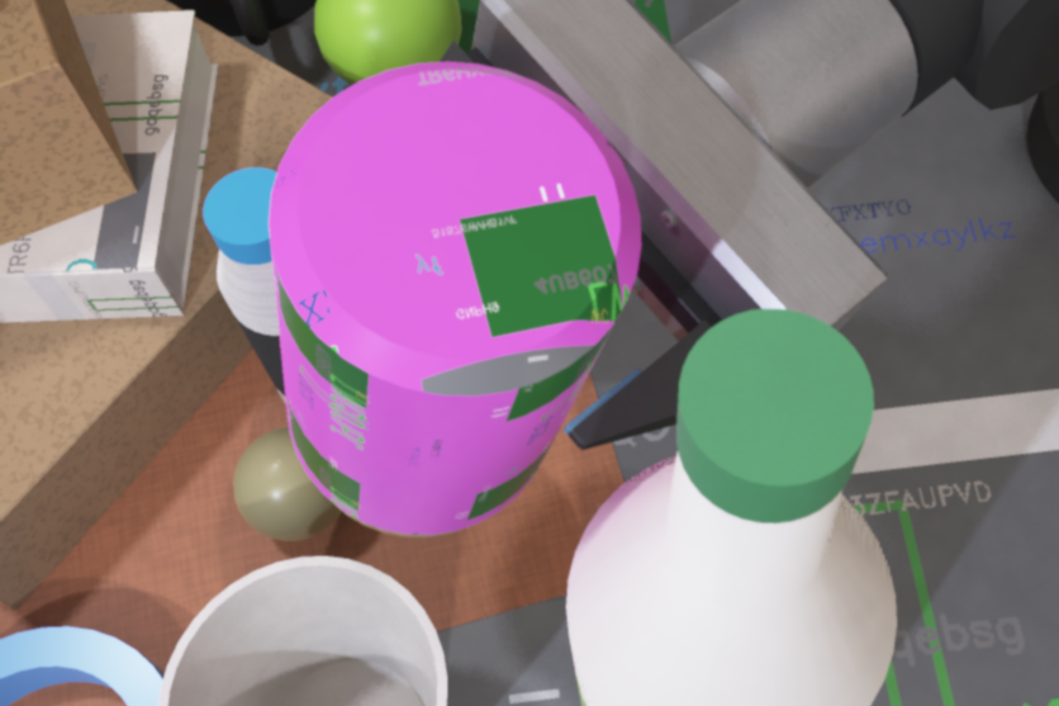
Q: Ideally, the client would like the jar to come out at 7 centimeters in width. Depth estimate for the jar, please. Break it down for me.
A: True span: about 7.8 cm
Opposite edges: (277, 314), (634, 279)
Apparent span = sqrt((634 - 277)^2 + (314 - 279)^2) = 359 px
Focal length: about 1310 px
Distance from the camera = focal length * true span / apparent span = 1310 * 7.8 / 359 = 28.5 cm
